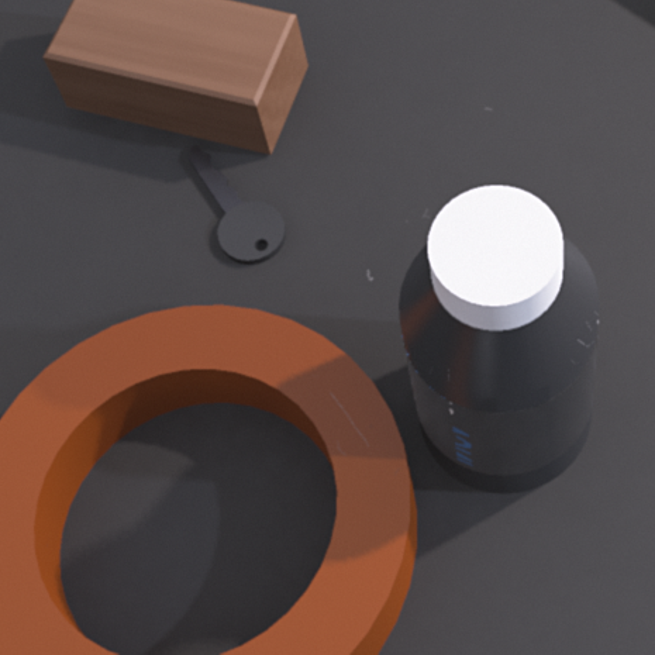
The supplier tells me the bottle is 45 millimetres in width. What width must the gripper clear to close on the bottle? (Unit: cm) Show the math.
True size = 4.5 cm (your figure)
Answer: 4.5 cm
